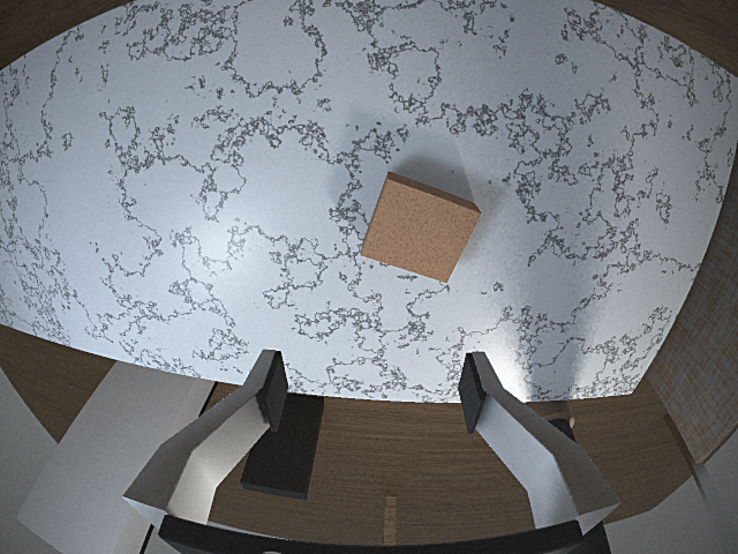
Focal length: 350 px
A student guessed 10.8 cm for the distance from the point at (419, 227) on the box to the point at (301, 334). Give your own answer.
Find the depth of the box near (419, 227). about 31.1 cm
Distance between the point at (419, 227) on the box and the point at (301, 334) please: about 20.8 cm
